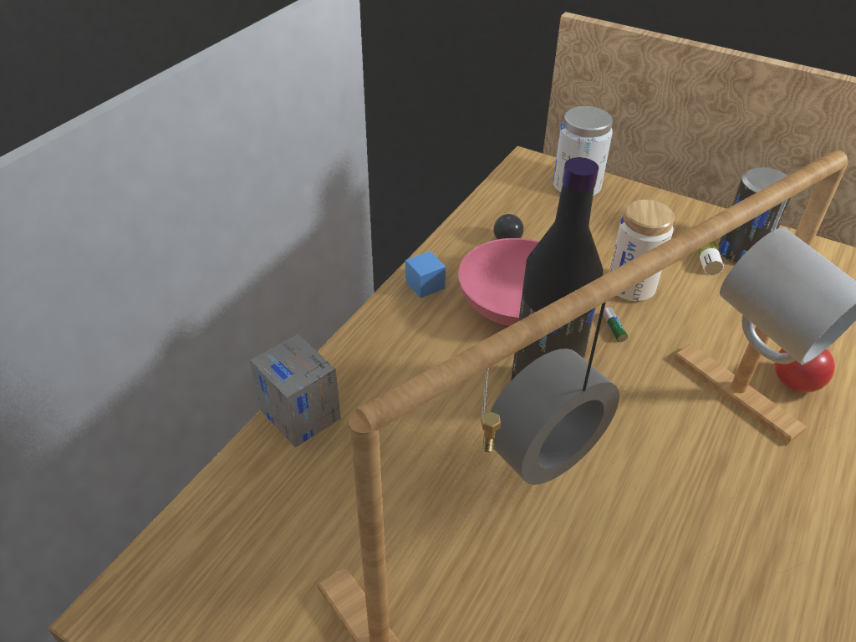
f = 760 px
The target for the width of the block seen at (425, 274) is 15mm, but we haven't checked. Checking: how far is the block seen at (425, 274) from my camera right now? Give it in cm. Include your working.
Real size ≈ 5.9 cm
Opposite edges: (405, 282), (445, 266)
Size in the image = √((445 − 405)² + (282 − 266)²) = 43 px
Distance from the camera = focal length × real size ÷ size in the image = 760 × 5.9 ÷ 43 = 104.3 cm
